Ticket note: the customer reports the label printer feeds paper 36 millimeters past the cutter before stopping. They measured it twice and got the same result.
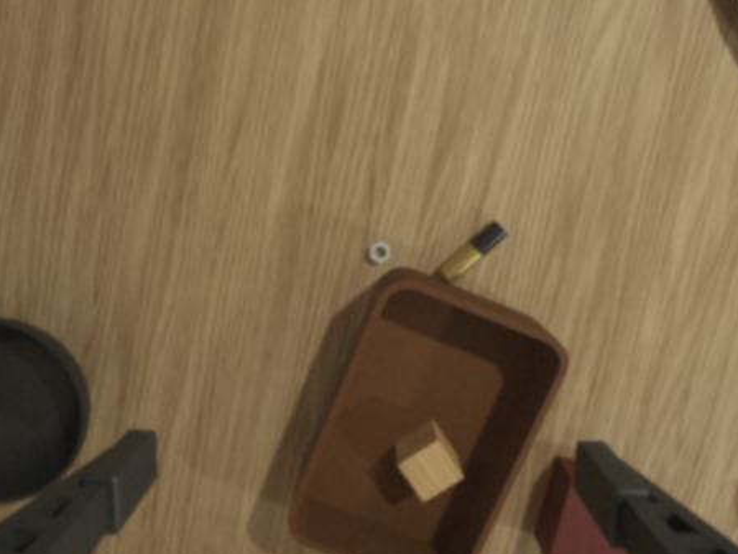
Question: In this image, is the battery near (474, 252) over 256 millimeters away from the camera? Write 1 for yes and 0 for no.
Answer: 1

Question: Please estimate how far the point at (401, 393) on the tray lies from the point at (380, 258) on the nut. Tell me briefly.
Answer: That's roughly 100 millimeters.

